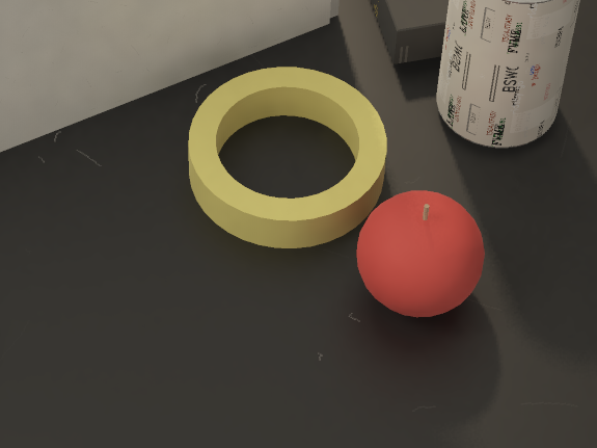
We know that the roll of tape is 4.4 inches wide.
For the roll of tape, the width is 4.4 inches.
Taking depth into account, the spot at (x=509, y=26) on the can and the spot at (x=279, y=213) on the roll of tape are 6.4 inches apart.
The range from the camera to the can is 42.5 inches.
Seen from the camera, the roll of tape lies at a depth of 43.4 inches.
